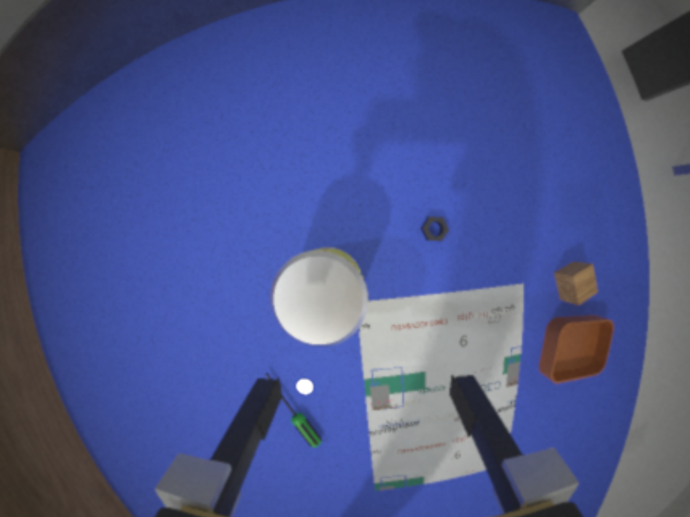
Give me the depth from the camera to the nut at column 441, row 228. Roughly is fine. Maybe 31 centimetres.
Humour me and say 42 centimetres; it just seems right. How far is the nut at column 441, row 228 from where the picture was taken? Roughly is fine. It's about 31 centimetres away.
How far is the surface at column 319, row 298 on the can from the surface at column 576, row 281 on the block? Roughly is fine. 30 centimetres
